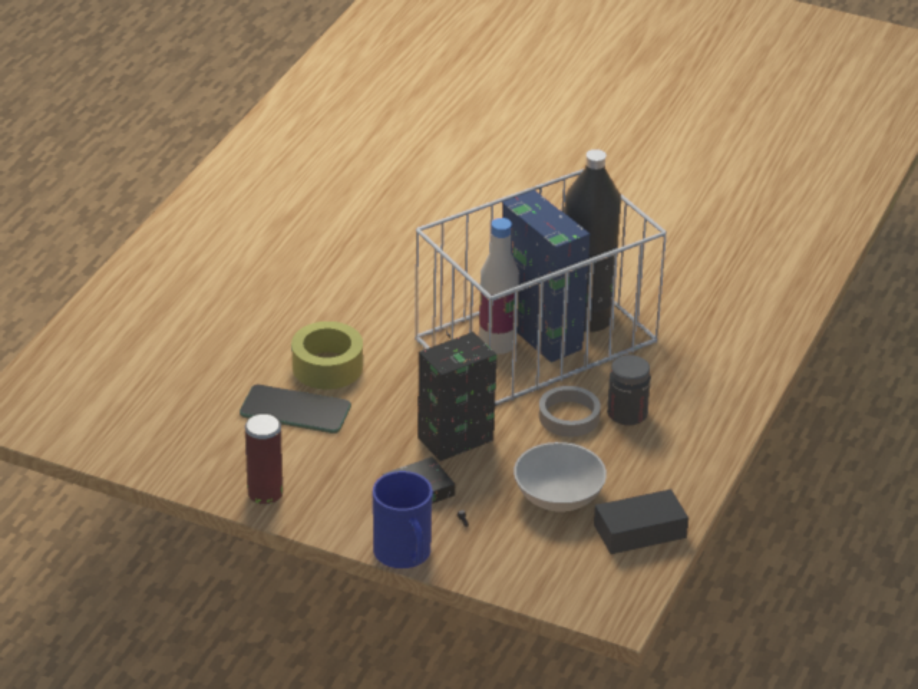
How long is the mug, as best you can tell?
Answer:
around 0.4 feet
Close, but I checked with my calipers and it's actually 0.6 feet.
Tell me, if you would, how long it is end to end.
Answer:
The answer is 0.6 feet.
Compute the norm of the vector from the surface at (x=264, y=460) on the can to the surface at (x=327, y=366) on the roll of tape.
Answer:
It comes to 1.3 feet.
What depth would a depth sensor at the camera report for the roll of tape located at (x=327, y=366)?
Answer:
17.4 feet from the camera.
